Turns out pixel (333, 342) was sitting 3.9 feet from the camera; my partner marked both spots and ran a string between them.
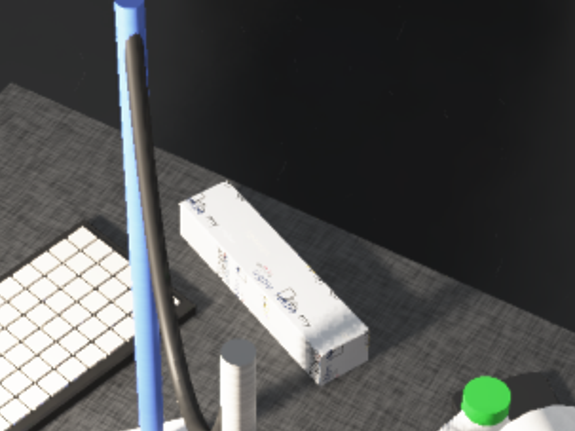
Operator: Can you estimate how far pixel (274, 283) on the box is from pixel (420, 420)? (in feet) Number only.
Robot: 0.4
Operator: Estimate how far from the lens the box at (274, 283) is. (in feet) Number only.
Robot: 4
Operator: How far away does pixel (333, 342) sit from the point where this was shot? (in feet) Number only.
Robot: 3.9
